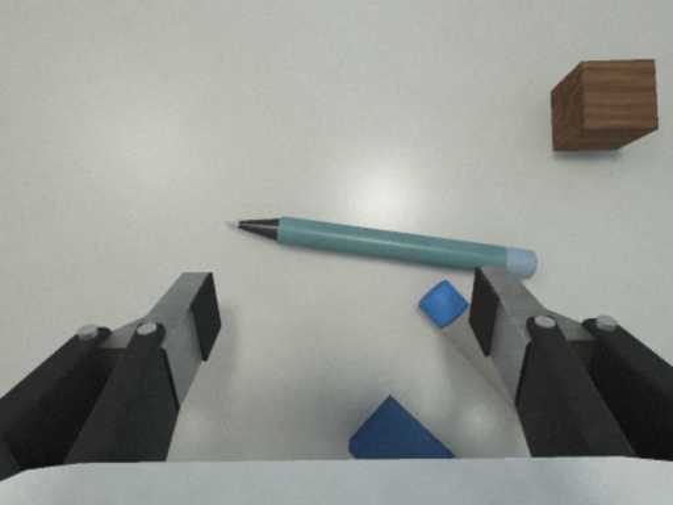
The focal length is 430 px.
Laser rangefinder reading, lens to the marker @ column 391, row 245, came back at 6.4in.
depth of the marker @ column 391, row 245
6.4in
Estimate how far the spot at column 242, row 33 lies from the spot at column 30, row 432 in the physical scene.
6.5in
